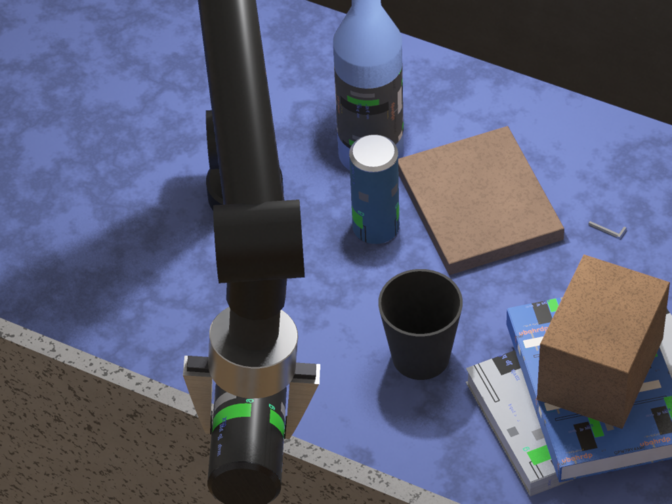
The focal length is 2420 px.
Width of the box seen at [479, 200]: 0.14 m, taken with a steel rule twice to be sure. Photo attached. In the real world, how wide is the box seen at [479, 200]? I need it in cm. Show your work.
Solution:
Real size ≈ 14.0 cm (given)
No estimate is needed, so the answer is 14.0 cm.
